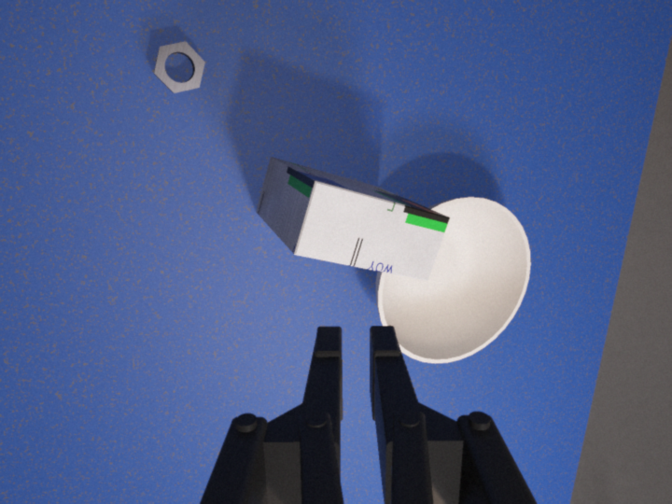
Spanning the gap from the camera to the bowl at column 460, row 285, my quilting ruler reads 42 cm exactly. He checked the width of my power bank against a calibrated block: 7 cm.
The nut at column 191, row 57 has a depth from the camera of 29 cm.
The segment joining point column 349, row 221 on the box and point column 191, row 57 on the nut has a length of 14 cm.
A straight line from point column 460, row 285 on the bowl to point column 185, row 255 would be 23 cm long.
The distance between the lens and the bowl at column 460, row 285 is 42 cm.
